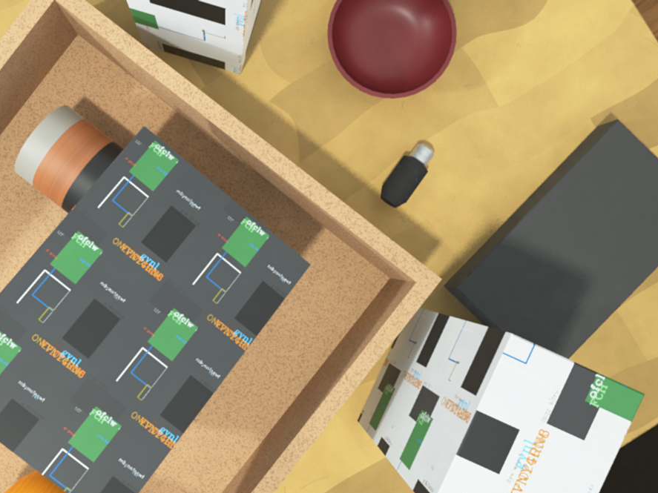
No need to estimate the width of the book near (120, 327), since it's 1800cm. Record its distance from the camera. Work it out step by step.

1800cm can't be right, so I'll go by the picture.
True span ≈ 12.7 cm
Edge pixels: (33, 254), (213, 392)
Span in pixels = √((213 − 33)² + (392 − 254)²) = 227 px
Focal length ≈ 740 px
Depth = focal length × true span ÷ span in pixels = 740 × 12.7 ÷ 227 = 41.4 cm
